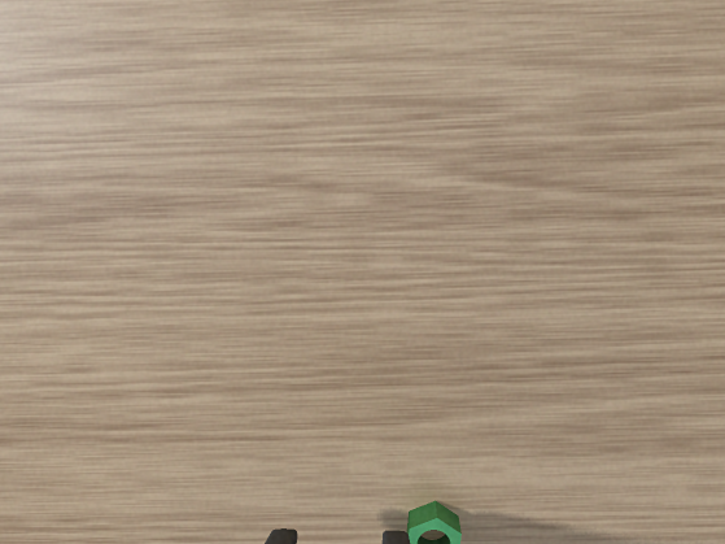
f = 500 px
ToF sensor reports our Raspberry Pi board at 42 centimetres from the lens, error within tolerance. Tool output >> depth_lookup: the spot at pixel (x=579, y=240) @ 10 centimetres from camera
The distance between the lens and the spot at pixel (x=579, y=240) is 10 centimetres.
